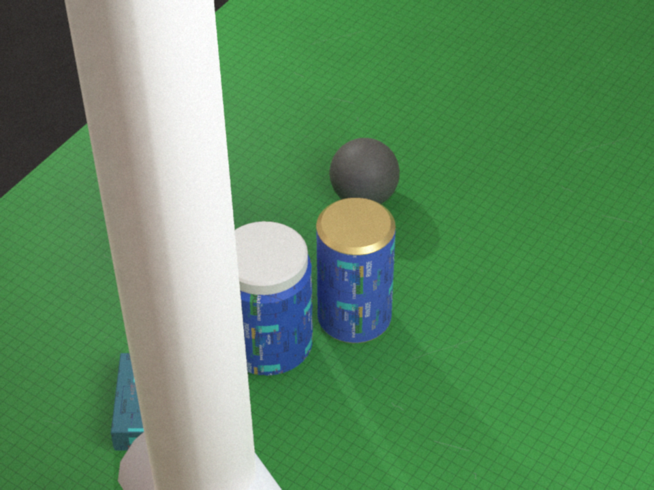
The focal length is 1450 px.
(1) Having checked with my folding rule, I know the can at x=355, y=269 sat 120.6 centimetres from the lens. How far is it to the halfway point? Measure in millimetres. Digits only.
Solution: 603
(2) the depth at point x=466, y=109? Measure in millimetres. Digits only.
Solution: 1494
